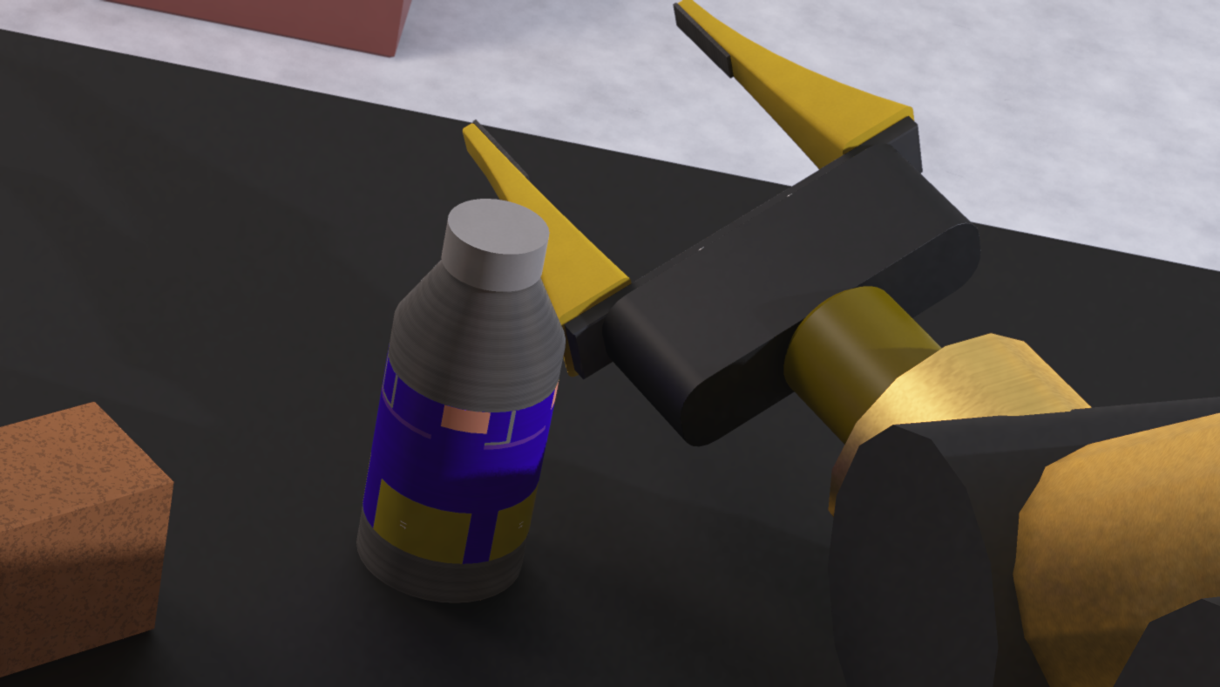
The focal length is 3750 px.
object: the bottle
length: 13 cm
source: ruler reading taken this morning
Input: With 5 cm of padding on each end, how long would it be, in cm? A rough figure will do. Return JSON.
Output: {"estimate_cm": 23}
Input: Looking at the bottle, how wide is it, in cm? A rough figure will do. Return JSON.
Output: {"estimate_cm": 5}
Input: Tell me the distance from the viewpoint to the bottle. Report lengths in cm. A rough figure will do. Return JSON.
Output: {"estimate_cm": 113}
